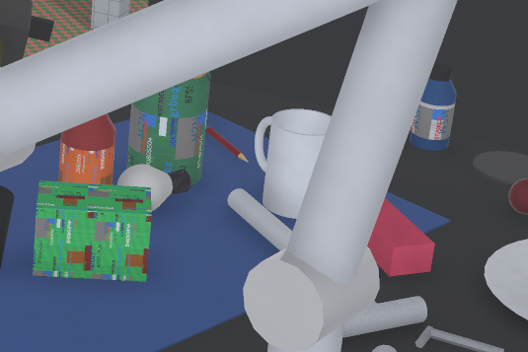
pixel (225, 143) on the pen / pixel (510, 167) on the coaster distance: 0.36 m.
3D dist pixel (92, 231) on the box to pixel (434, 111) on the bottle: 0.58 m.
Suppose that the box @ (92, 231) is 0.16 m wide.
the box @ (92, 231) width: 0.16 m.
